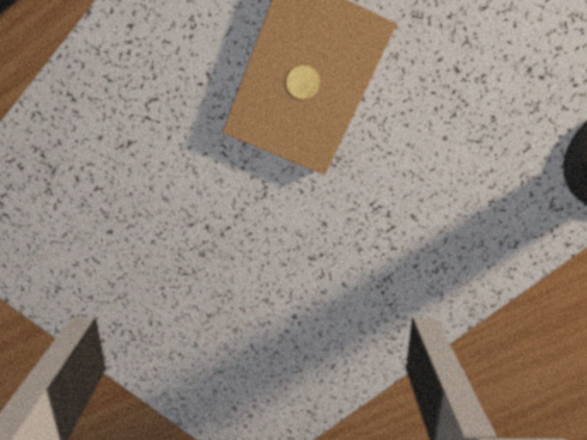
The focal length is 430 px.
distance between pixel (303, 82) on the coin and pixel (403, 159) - 110 mm
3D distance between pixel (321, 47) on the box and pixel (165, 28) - 120 mm
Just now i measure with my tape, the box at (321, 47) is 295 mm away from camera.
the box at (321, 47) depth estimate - 295 mm
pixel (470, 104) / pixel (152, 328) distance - 347 mm
